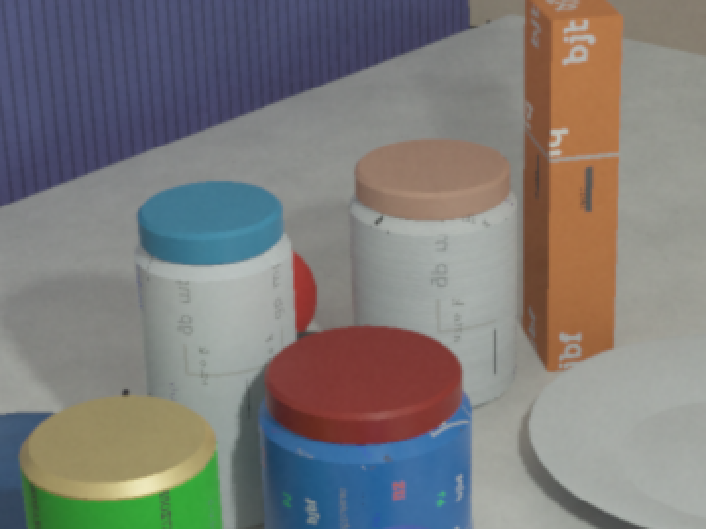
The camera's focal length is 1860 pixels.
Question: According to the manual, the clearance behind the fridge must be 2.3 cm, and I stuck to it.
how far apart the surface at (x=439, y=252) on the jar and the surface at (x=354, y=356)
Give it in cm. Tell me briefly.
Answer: The distance is about 12.1 cm.

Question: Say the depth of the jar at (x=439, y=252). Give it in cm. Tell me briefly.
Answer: It's roughly 88.7 cm from the lens.

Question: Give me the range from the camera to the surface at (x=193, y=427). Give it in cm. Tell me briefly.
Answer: Close to 70.1 cm.

